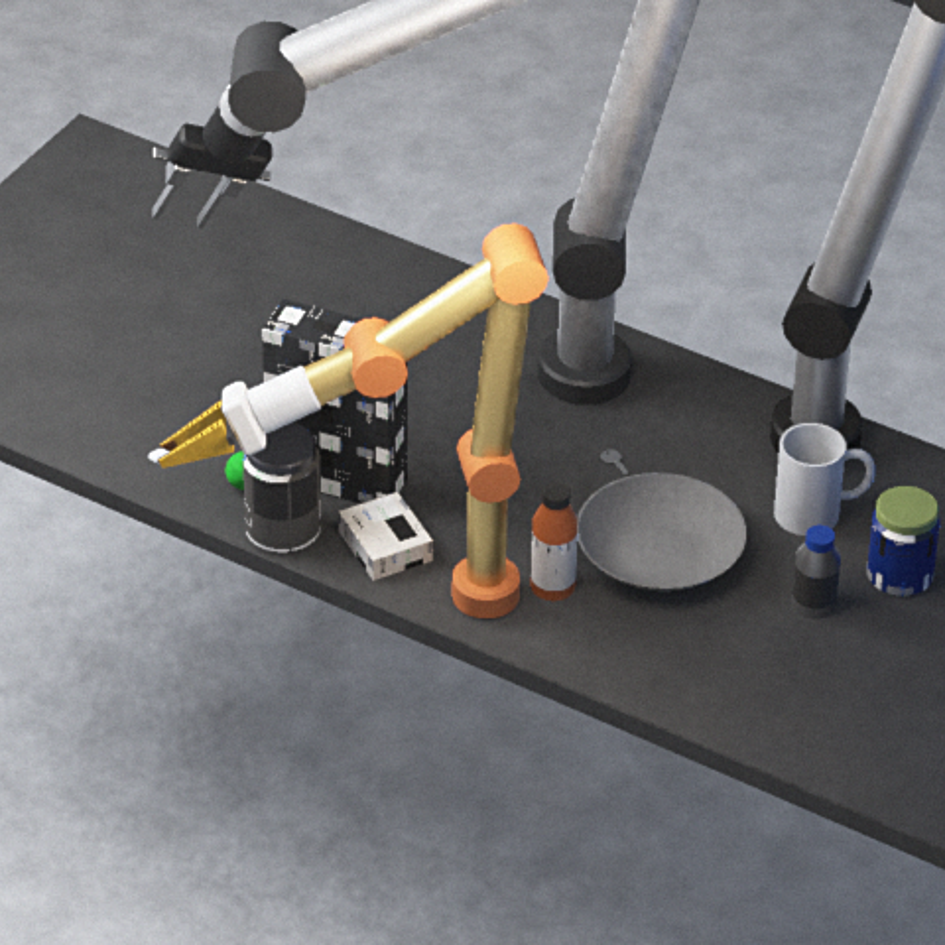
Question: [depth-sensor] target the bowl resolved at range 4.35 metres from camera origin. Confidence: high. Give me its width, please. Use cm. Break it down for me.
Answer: Depth ≈ 435.0 cm (given)
Edges: (577, 531), (745, 531)
Span in the image = 745 - 577 = 168 px
Focal length ≈ 4010 px
Physical span = depth · span in the image / focal length = 435.0 · 168 / 4010 = 18.2 cm
